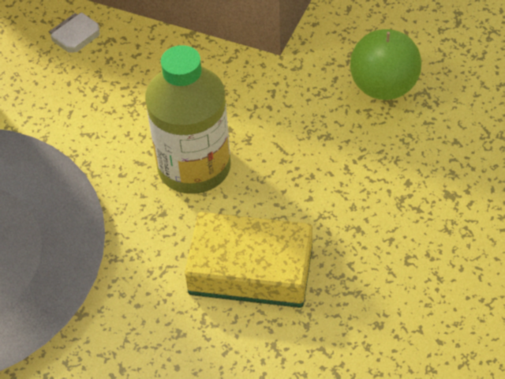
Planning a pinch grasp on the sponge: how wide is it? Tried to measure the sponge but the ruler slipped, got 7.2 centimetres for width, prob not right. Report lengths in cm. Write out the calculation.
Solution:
Depth ~ 85.7 cm
Endpoints: (243, 301), (253, 218)
Size in the image = sqrt((253 - 243)**2 + (301 - 218)**2) = 84 px
Focal length ~ 1110 px
Actual size = depth * size in the image / focal length = 85.7 * 84 / 1110 = 6.5 cm
